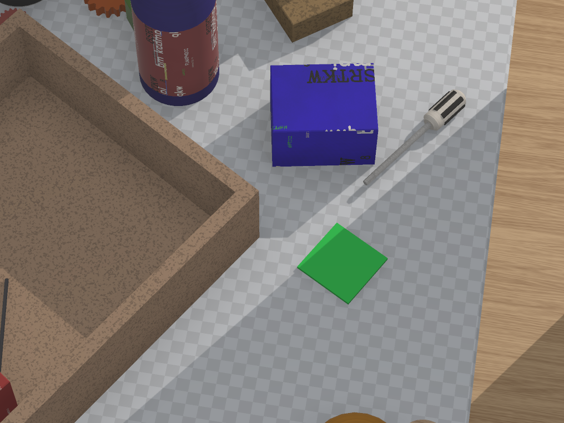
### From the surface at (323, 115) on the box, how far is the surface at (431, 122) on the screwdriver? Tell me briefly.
Around 10 cm, point to point.

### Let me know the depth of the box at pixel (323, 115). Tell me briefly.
Maybe 135 cm.

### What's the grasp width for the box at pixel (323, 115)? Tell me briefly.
Probably around 8 cm.

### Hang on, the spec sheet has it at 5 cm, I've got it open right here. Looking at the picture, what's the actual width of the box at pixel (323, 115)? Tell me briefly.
5 cm

